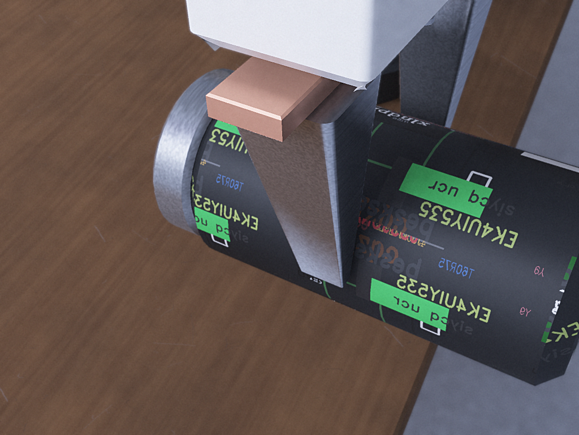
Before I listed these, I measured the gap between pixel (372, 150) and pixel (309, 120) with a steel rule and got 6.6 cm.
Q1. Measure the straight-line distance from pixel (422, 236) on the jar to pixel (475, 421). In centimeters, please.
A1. 106.1

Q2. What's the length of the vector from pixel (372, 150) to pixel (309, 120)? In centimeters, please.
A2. 6.6

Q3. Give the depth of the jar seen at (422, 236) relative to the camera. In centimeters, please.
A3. 20.6

